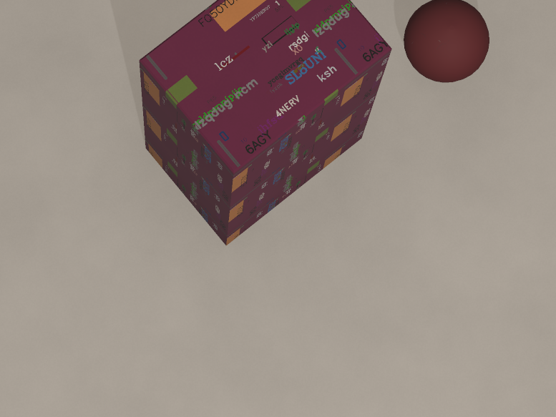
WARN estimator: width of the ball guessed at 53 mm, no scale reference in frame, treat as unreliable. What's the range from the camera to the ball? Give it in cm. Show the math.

Actual size ≈ 4.2 cm
Edge pixels: (406, 53), (486, 26)
Apparent size = √((486 - 406)² + (53 - 26)²) = 84 px
Focal length ≈ 2110 px
Depth = focal length × actual size / apparent size = 2110 × 4.2 / 84 = 105.5 cm
